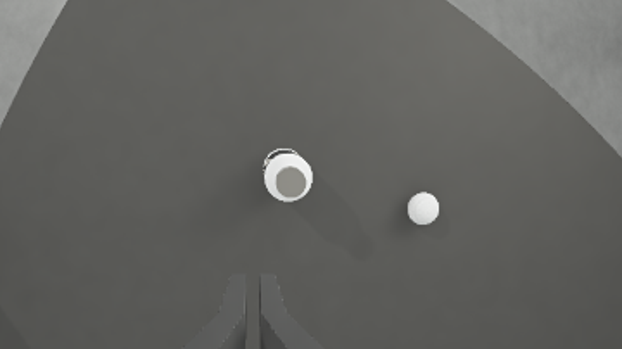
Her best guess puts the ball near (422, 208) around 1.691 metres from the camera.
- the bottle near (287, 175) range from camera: 0.413 metres
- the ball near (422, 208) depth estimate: 0.509 metres
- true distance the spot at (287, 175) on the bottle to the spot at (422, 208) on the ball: 0.19 metres
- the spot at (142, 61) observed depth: 0.476 metres
